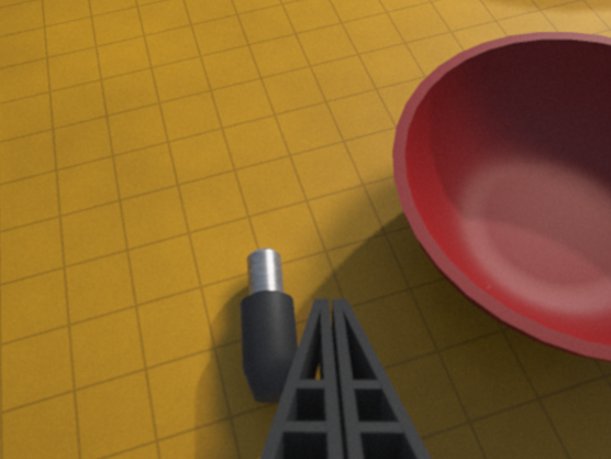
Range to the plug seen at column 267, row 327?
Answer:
4.9 inches
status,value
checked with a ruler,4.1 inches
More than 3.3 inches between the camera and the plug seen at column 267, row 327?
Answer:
Yes
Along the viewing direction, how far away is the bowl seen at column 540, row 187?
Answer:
5.1 inches
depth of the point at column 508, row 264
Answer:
4.7 inches
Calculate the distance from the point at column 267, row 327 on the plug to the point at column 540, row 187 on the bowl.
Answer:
2.9 inches
